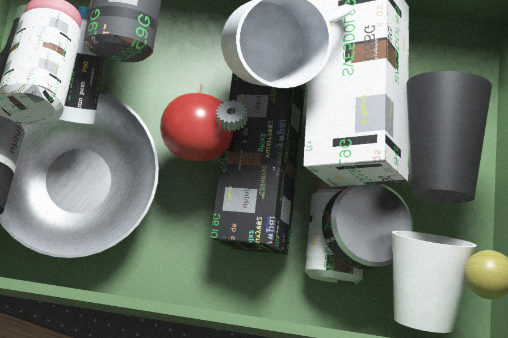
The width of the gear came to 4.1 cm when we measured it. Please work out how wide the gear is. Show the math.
Actual span = 4.1 cm (given)
So the width is 4.1 cm.
